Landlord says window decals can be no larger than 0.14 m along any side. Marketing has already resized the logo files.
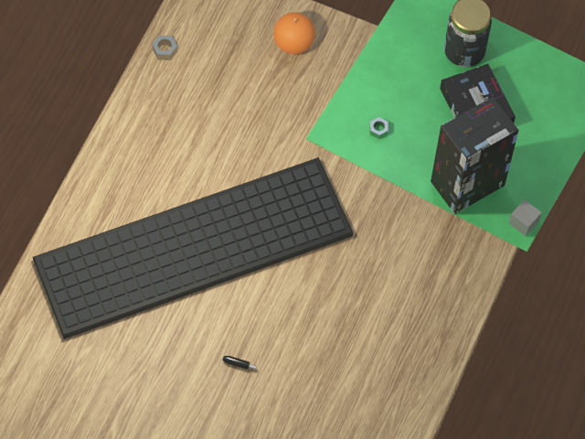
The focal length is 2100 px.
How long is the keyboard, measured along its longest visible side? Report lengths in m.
0.43 m
